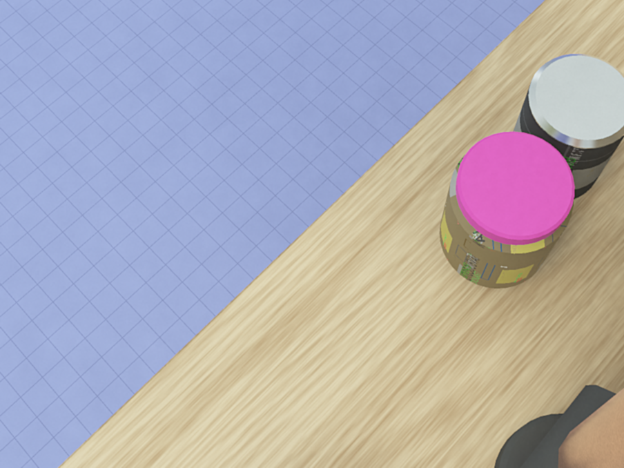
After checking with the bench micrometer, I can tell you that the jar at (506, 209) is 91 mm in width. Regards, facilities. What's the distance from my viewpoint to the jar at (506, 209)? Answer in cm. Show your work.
Physical size ≈ 9.1 cm (as stated)
Edge pixels: (452, 176), (556, 242)
Size in the image = √((556 − 452)² + (242 − 176)²) = 123 px
Focal length ≈ 870 px
Depth = focal length × physical size ÷ size in the image = 870 × 9.1 ÷ 123 = 64.4 cm
